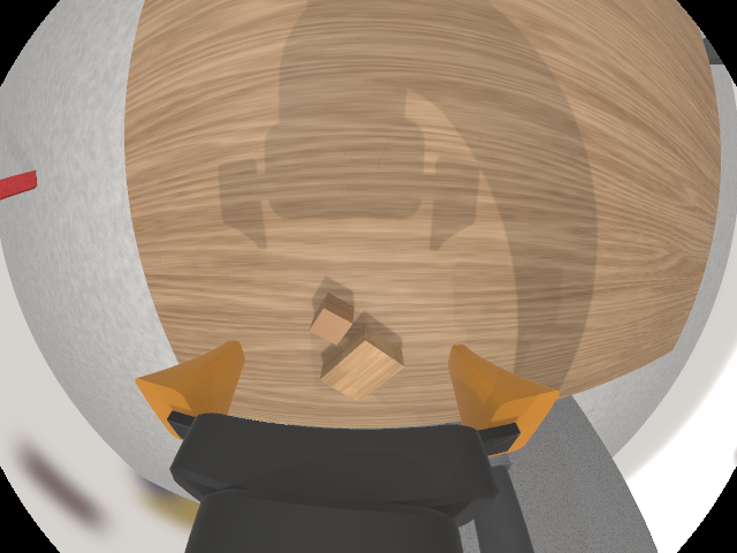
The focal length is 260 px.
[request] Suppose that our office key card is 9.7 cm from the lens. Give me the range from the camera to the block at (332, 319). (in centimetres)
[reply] 16.9 cm.
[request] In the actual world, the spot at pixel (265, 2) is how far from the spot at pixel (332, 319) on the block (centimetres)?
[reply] 24 cm.
